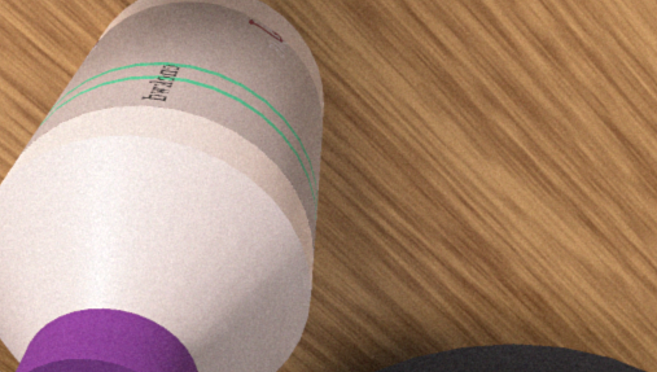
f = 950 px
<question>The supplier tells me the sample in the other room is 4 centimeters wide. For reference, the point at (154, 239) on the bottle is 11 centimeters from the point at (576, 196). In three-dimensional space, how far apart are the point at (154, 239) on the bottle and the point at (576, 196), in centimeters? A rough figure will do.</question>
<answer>11 centimeters</answer>
